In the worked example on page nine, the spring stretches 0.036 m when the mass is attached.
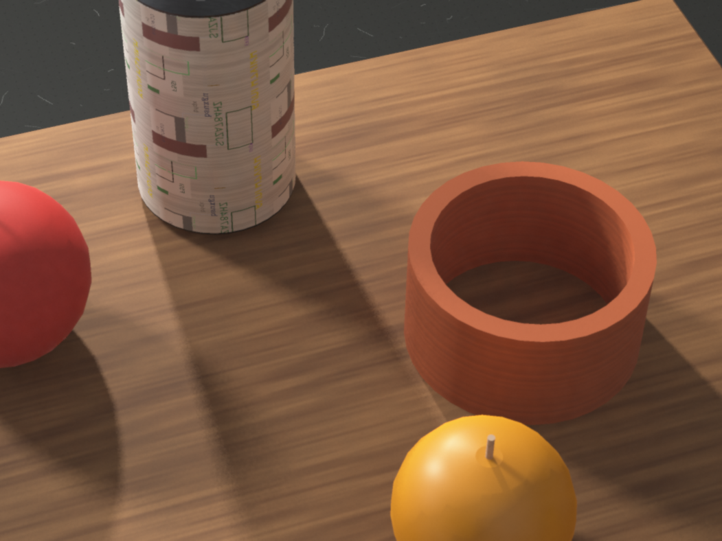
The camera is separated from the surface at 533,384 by 0.661 m.
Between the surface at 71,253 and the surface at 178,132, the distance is 0.067 m.
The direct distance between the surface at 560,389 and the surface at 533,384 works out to 0.011 m.
